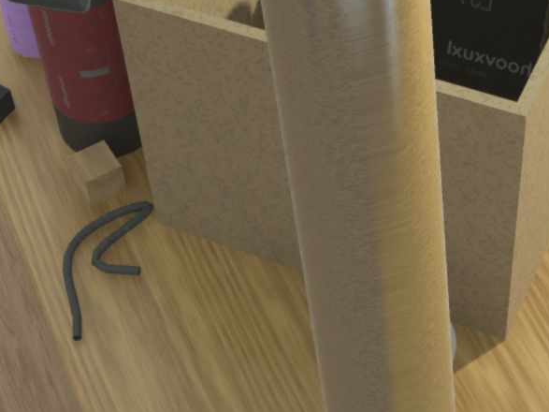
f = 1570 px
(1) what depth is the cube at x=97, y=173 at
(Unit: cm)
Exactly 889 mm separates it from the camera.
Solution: The camera is 88.9cm from the cube at x=97, y=173.
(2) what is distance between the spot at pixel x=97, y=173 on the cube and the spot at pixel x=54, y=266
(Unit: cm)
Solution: 5.8cm
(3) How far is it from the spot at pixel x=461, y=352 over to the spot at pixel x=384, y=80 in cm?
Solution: I get 48cm.
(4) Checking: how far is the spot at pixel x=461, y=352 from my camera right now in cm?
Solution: The camera is 82.6cm from the spot at pixel x=461, y=352.
